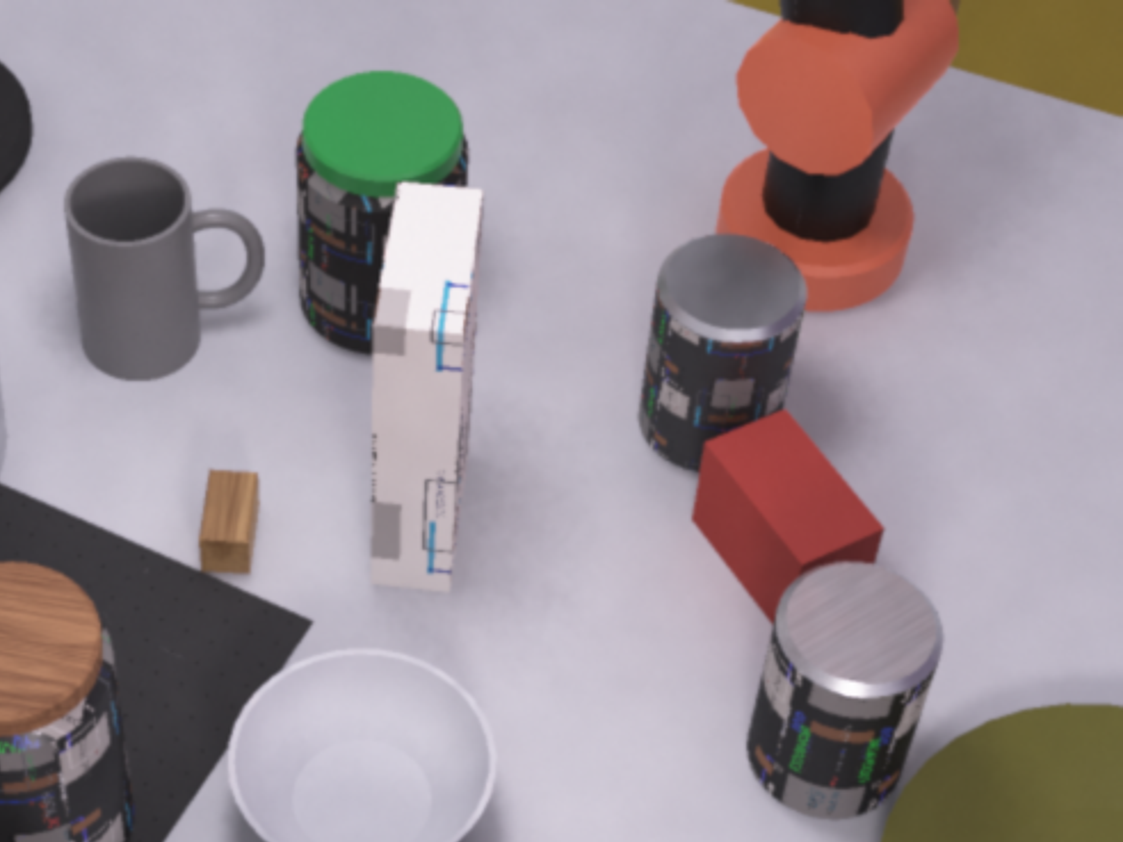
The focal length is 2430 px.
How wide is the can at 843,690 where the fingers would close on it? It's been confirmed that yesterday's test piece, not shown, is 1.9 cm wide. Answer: Approximately 7.1 cm.
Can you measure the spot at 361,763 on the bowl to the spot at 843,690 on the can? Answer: The distance is about 23.4 cm.
